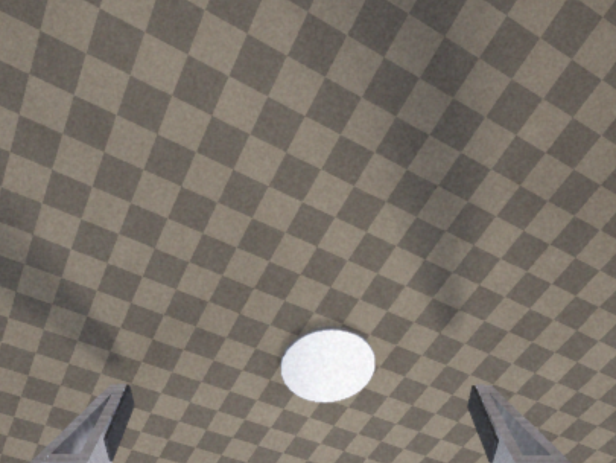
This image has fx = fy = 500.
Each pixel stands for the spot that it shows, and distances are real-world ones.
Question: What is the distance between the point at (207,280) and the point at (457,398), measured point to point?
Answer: 3.2 inches

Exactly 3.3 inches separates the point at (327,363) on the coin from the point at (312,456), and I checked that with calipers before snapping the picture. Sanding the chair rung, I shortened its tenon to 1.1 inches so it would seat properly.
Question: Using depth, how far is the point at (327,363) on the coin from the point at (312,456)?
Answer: 3.3 inches

